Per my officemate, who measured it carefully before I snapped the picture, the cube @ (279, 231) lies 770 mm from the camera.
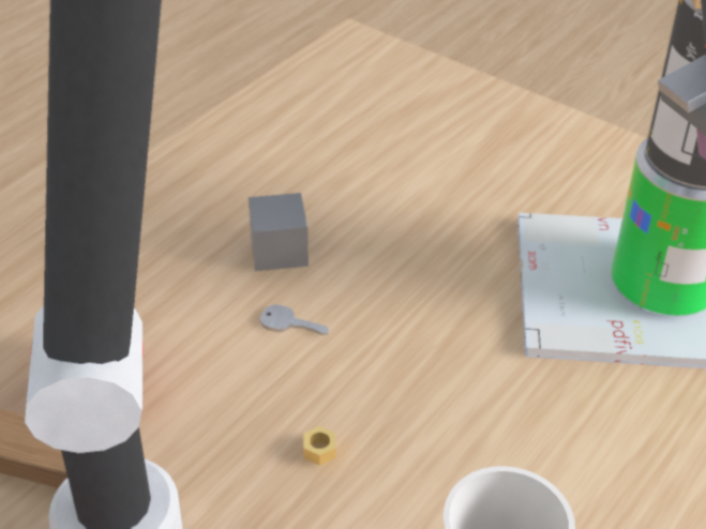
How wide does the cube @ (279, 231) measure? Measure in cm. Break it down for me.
Depth ≈ 77.0 cm (given)
Endpoints: (251, 234), (307, 229)
Size in pixels = sqrt((307 - 251)^2 + (234 - 229)^2) = 56 px
Focal length ≈ 1140 px
Real size = depth * size in pixels / focal length = 77.0 * 56 / 1140 = 3.8 cm
